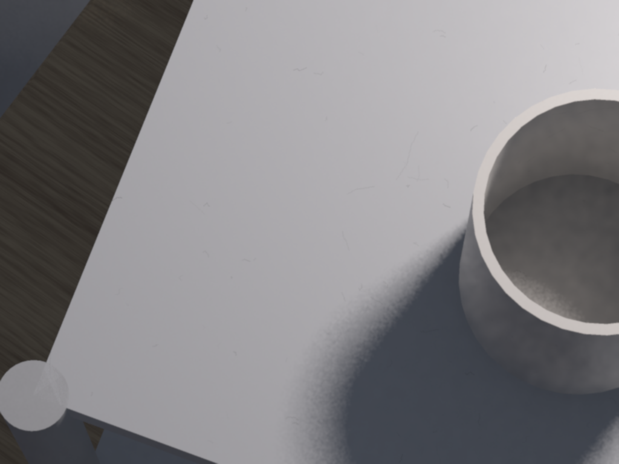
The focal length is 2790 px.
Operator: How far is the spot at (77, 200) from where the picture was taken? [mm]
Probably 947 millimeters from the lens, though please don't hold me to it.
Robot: ~1340 millimeters
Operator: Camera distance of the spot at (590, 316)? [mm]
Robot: ~810 millimeters
